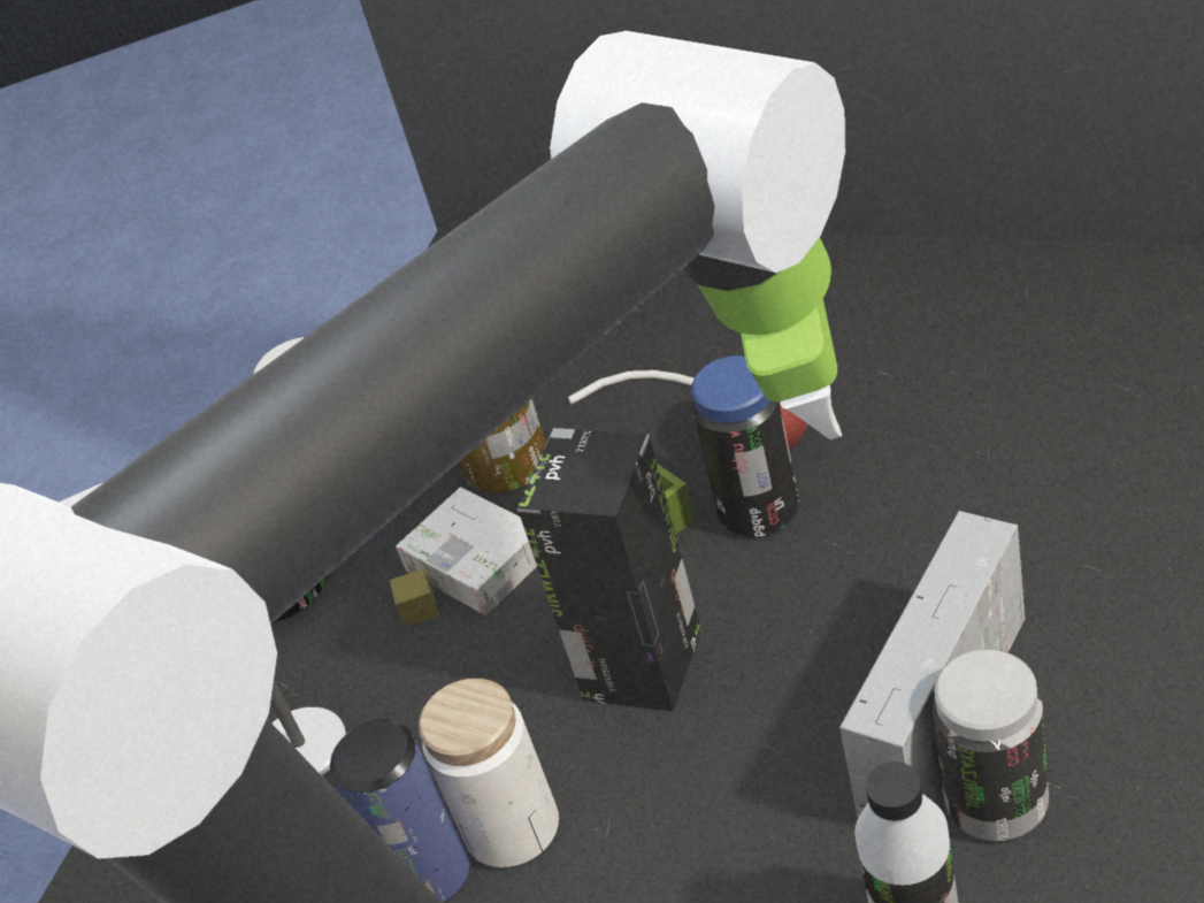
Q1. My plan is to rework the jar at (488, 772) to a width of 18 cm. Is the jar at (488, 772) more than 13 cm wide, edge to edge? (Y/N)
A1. N.

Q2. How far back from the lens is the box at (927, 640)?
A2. 113 cm.

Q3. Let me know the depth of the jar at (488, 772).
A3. 110.7 cm.

